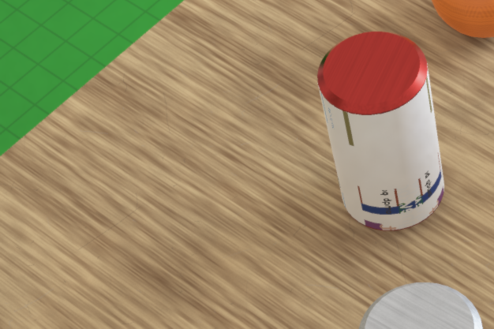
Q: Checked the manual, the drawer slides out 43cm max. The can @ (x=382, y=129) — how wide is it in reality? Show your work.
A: Depth ≈ 109.6 cm
Edge pixels: (329, 138), (435, 123)
Size in pixels = √((435 − 329)² + (138 − 123)²) = 107 px
Focal length ≈ 1810 px
Physical size = depth × size in pixels ÷ focal length = 109.6 × 107 ÷ 1810 = 6.5 cm
